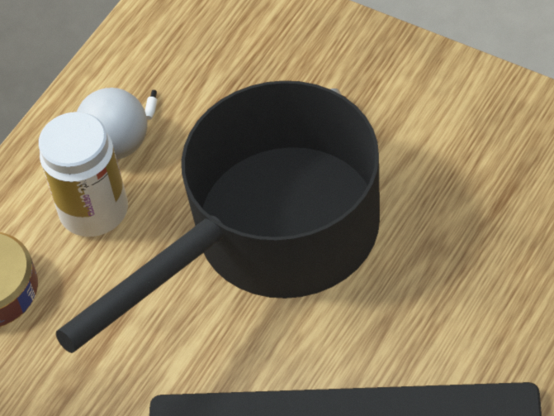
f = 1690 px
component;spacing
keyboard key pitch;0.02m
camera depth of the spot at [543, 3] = 2.74m
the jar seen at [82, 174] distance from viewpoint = 1.46m
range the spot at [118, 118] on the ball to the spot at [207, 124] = 0.09m
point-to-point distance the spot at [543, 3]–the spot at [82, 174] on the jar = 1.45m
